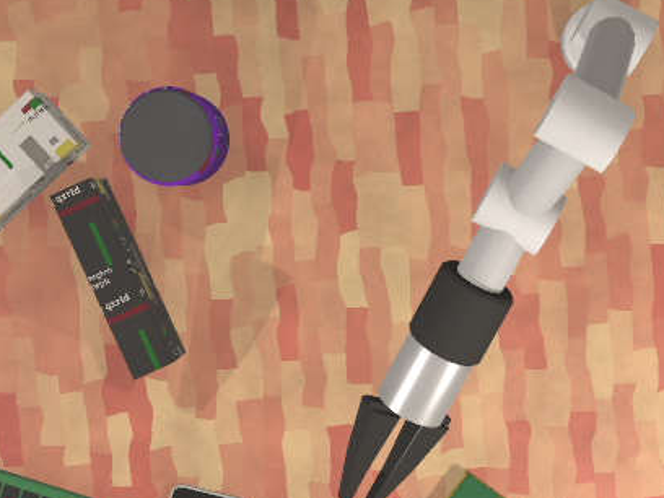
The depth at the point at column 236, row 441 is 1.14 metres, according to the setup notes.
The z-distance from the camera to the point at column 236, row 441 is 1.14 metres.
